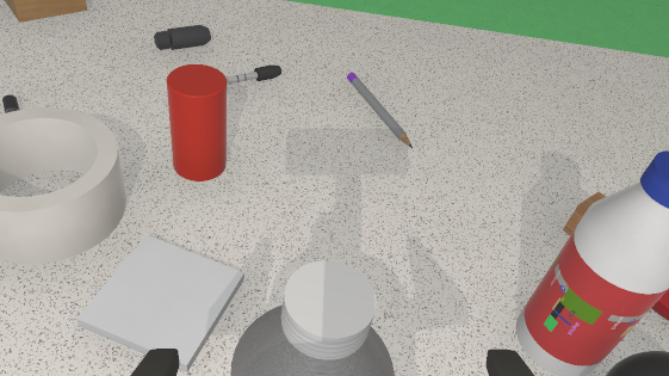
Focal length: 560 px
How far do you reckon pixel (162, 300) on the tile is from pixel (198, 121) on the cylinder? 12.4 cm
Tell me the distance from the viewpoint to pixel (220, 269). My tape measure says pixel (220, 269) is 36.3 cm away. 36.3 cm
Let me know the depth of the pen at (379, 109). 51.7 cm
